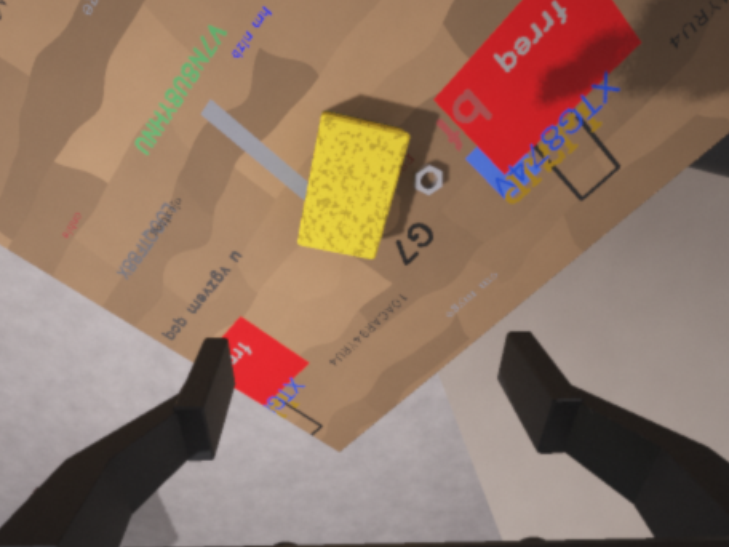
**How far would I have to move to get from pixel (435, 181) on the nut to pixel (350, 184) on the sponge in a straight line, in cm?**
7.4 centimetres

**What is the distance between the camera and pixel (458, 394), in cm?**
84.2 centimetres

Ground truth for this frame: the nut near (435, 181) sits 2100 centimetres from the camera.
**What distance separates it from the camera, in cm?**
That 2100 centimetres doesn't fit this picture. I'd estimate 32.5 centimetres.

